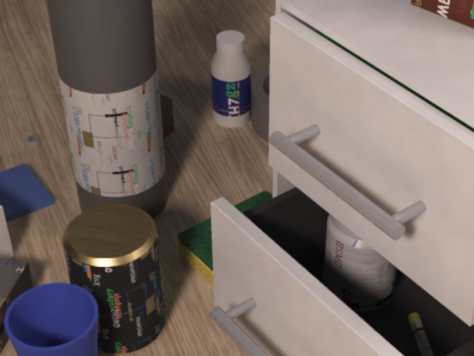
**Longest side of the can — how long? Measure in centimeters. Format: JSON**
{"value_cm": 12.6}

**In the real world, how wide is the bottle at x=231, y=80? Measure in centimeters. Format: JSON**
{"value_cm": 4.2}

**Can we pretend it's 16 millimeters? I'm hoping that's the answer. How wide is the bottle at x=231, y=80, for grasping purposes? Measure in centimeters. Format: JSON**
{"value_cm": 4.2}

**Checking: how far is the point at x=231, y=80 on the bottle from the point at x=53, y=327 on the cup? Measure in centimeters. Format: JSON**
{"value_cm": 36.3}

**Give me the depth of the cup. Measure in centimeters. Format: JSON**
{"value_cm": 73.5}

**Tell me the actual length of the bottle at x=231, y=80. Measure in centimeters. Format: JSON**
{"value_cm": 10.8}

